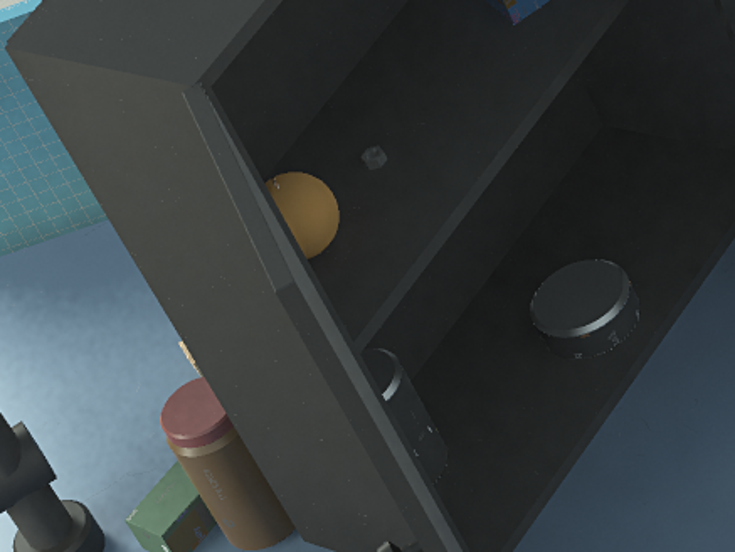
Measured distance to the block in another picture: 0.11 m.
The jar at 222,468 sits 2.6 m from the camera.
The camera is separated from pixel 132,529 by 2.7 m.
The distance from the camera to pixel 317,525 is 2.6 m.
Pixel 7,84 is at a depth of 3 m.
